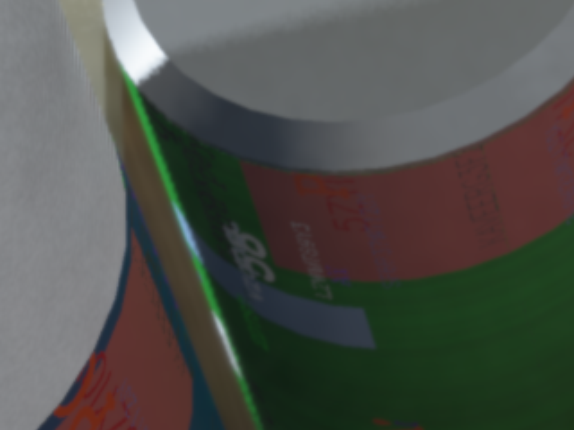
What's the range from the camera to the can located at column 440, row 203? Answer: Approximately 0.488m.
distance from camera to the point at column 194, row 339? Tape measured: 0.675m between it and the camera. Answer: 0.675m.
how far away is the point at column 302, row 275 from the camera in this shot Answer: Approximately 0.551m.
